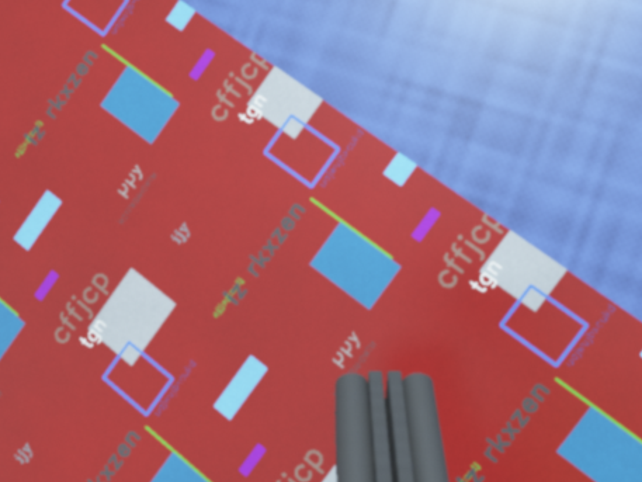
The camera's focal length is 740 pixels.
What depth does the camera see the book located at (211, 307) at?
0.15 m
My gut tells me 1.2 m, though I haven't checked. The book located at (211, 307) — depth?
0.15 m
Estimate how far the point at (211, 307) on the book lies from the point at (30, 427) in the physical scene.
0.047 m
